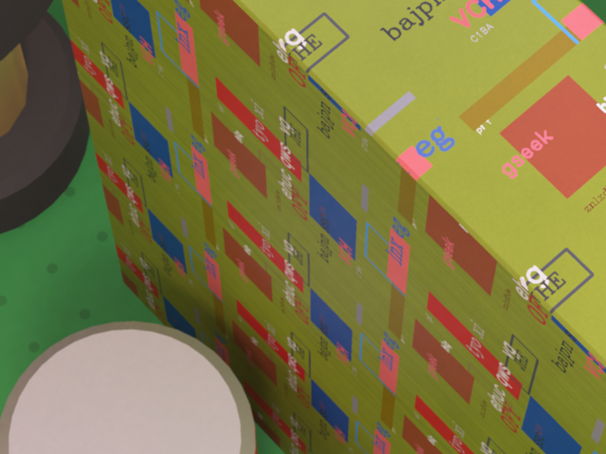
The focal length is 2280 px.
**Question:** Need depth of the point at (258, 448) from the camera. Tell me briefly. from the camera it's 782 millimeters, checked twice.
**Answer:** You said it's 782 millimeters.

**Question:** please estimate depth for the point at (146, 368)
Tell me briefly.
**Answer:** 674 millimeters from the camera.

